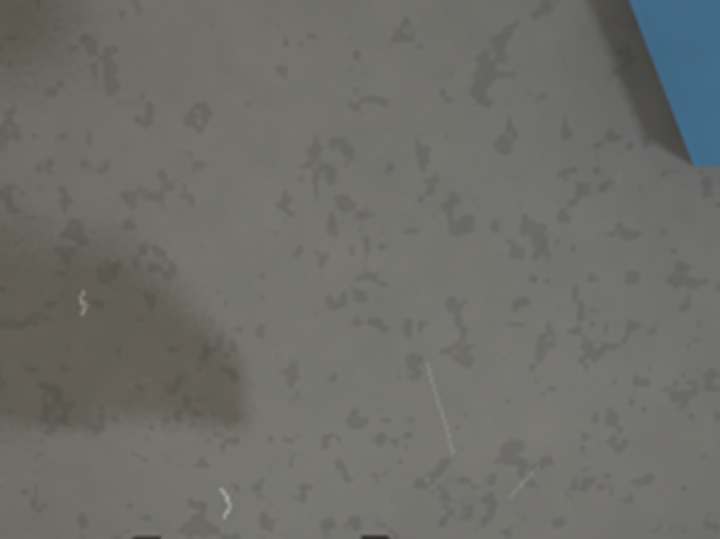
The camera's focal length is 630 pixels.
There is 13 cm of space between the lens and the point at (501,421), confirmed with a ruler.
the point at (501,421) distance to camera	13 cm
